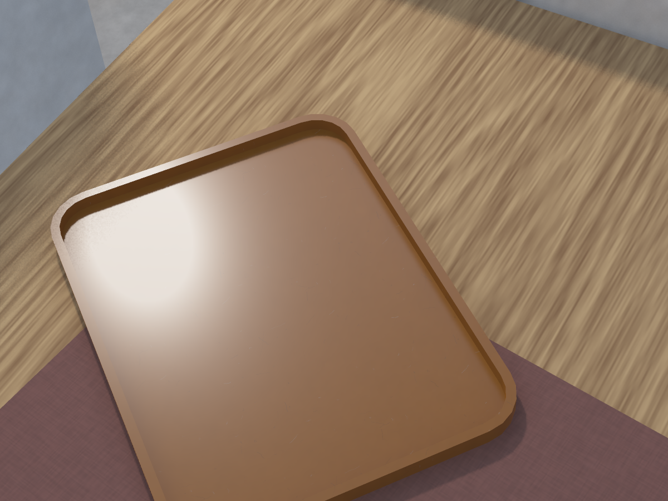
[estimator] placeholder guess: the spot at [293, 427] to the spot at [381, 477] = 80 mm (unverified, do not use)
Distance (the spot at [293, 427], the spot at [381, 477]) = 62 mm
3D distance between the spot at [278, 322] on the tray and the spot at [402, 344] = 76 mm
